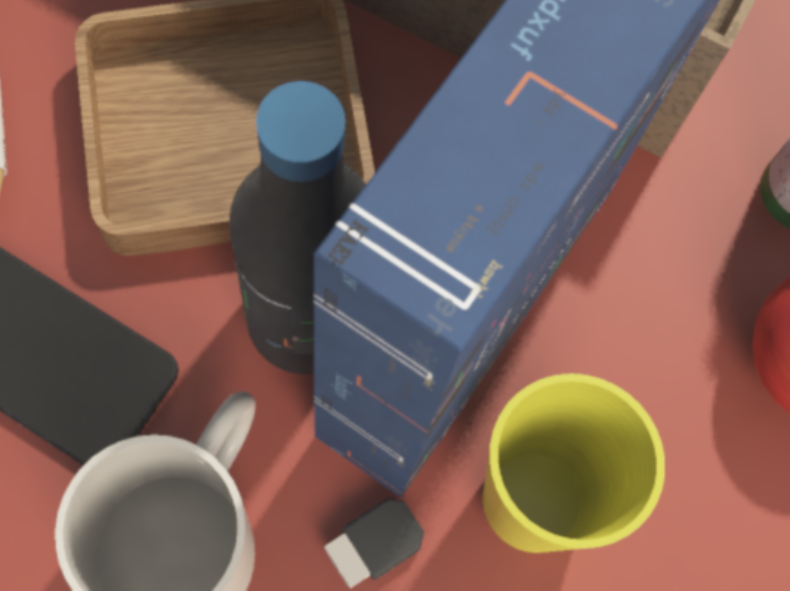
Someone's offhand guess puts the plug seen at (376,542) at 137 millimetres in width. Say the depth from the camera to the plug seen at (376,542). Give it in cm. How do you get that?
Real size ≈ 2.7 cm
Edge pixels: (359, 518), (392, 568)
Apparent size = √((392 − 359)² + (568 − 518)²) = 60 px
Focal length ≈ 1290 px
Distance from the camera = focal length × real size / apparent size = 1290 × 2.7 / 60 = 58.1 cm
